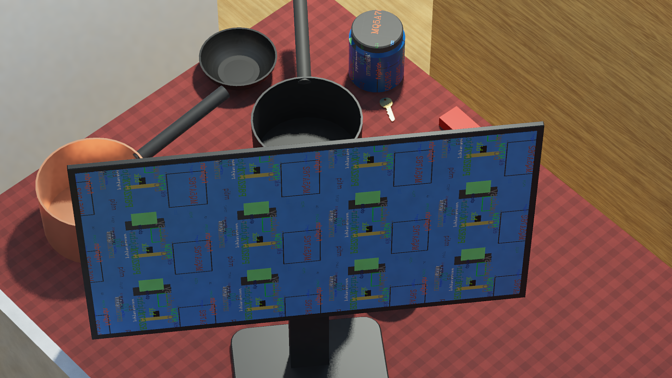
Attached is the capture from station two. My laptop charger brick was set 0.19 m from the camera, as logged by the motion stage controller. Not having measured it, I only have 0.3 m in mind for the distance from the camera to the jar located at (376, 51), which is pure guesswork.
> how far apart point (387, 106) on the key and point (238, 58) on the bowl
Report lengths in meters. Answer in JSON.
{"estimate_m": 0.26}
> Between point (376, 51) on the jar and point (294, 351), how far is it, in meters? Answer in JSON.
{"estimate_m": 0.55}
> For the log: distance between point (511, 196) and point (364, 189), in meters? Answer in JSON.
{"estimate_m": 0.2}
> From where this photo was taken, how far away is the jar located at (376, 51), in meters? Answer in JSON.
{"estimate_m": 3.54}
